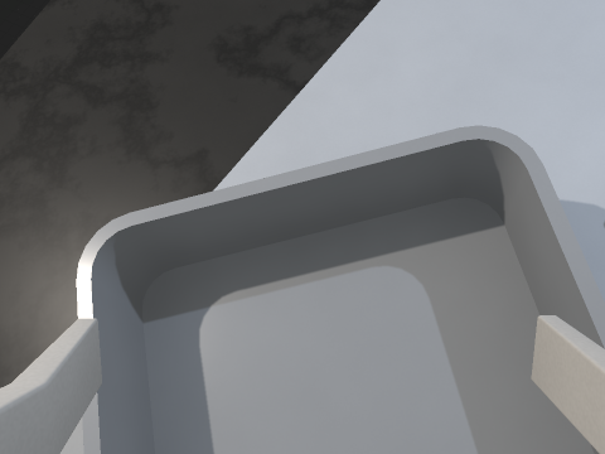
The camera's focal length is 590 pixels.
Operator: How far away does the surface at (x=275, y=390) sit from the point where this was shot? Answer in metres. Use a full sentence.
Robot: The camera sees the surface at (x=275, y=390) at a depth of 0.232 metres.
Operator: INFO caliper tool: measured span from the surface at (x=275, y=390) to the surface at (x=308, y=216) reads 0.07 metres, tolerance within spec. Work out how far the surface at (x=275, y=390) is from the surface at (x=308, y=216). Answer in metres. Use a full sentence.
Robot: In the real scene, the surface at (x=275, y=390) and the surface at (x=308, y=216) are separated by 0.07 metres, point to point.
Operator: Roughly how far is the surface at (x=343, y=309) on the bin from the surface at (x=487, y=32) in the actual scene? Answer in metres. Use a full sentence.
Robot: Measured in 3D, the distance from the surface at (x=343, y=309) on the bin to the surface at (x=487, y=32) is 0.155 metres.
